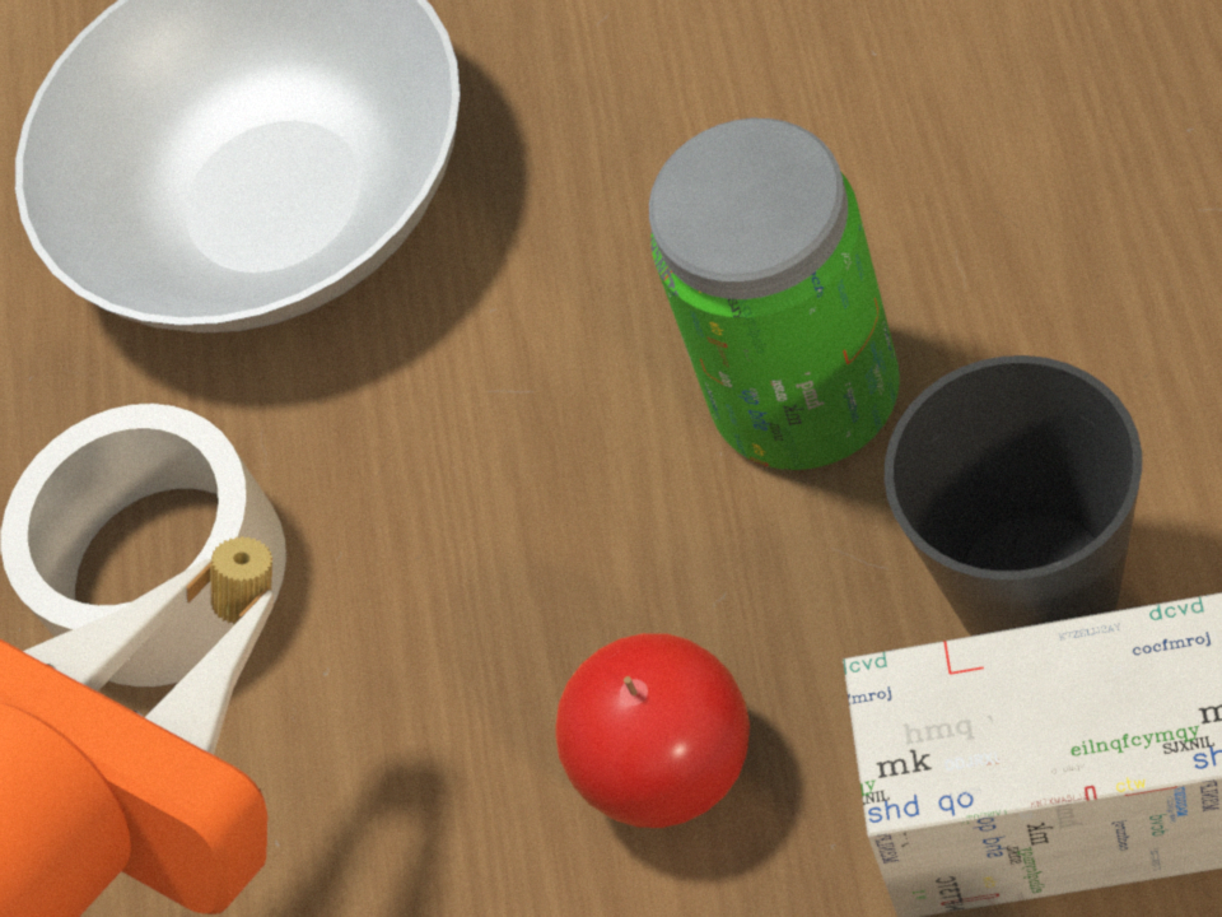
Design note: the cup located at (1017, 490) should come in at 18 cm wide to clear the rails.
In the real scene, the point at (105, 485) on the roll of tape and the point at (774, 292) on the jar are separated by 30.1 cm, point to point.
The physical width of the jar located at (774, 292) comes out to 7.2 cm.
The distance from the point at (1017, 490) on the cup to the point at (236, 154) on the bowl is 37.9 cm.
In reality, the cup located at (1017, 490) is 8.3 cm wide.
